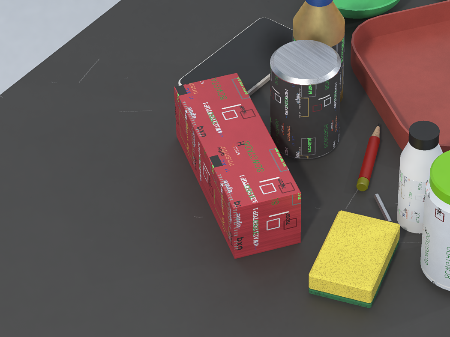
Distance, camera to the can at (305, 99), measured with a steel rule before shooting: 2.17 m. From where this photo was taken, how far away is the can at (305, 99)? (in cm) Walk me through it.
Distance ≈ 217.0 cm (your figure)
There's nothing to calculate: the depth is 217.0 cm.
